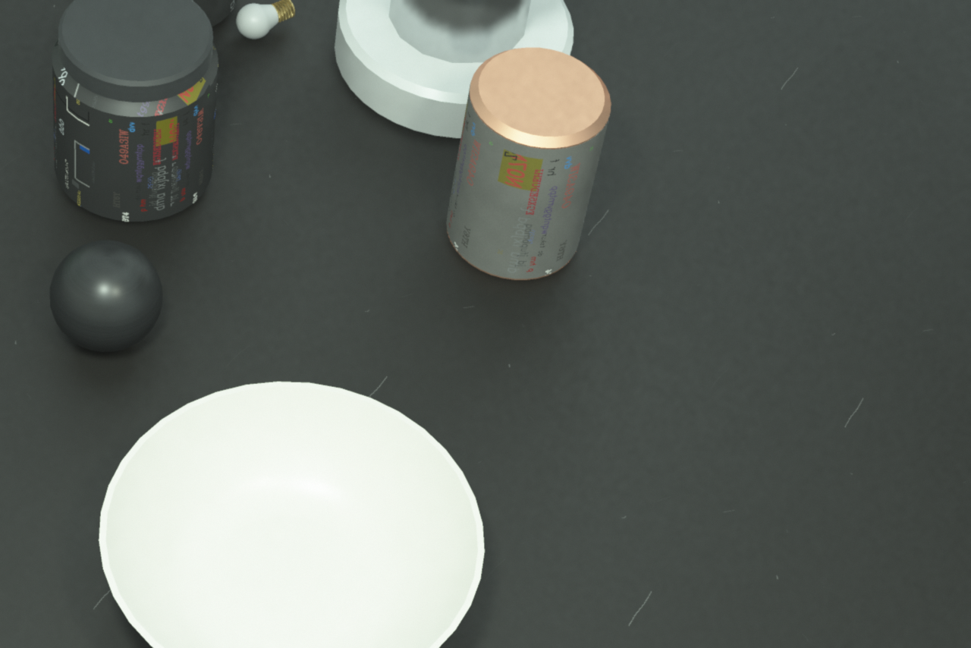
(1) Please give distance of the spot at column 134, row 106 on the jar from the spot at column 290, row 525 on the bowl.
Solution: ~9.1 in.
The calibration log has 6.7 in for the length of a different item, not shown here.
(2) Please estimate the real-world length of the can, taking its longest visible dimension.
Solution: ~5 in.
